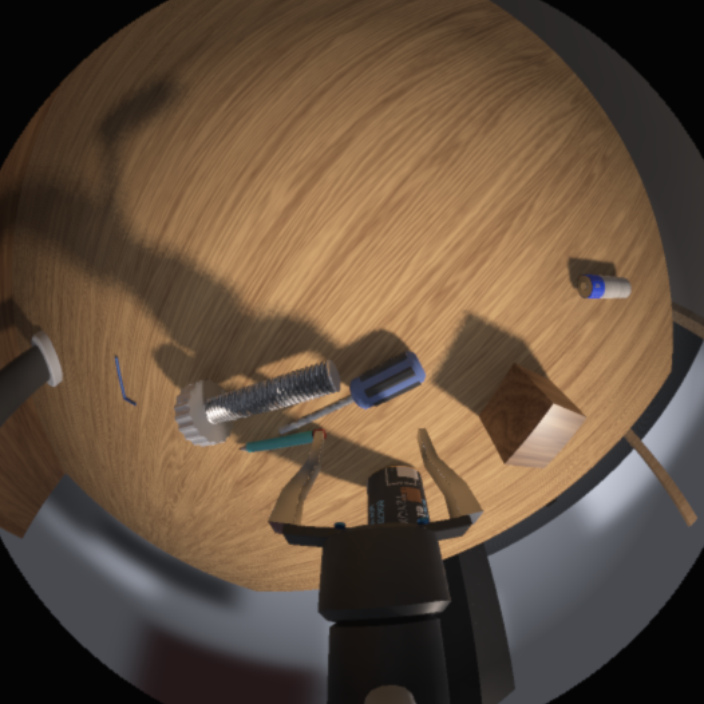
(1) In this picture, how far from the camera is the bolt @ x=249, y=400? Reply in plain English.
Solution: The range from the camera to the bolt @ x=249, y=400 is 14.2 cm.
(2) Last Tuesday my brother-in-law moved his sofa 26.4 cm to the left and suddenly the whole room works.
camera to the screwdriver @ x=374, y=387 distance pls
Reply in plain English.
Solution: Measured from the camera, the screwdriver @ x=374, y=387 is 14.6 cm away.
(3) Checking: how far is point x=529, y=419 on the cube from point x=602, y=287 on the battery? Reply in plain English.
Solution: A string stretched from point x=529, y=419 on the cube to point x=602, y=287 on the battery would measure 11.7 cm.
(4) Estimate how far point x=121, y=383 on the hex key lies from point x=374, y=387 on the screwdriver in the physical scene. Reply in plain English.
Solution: The distance from point x=374, y=387 on the screwdriver to point x=121, y=383 on the hex key is 25.8 cm.
